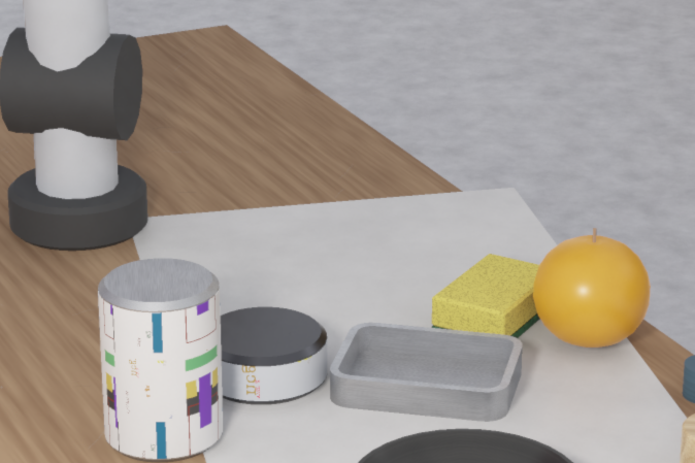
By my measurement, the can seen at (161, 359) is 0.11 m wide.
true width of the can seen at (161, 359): 0.11 m
